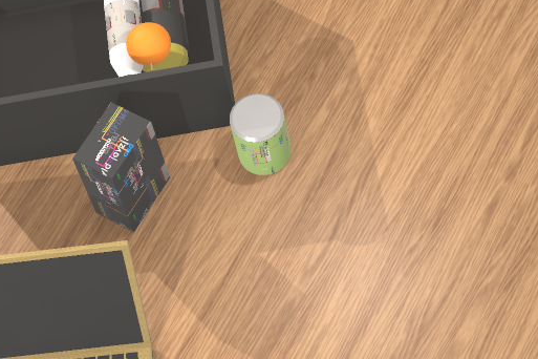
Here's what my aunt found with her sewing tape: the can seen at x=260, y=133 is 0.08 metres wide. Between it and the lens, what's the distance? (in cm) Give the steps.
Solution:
True size = 8.0 cm (given)
Edges: (235, 140), (287, 127)
Apparent size = sqrt((287 - 235)**2 + (140 - 127)**2) = 54 px
Focal length ~ 1910 px
Depth = focal length * true size / apparent size = 1910 * 8.0 / 54 = 283.0 cm
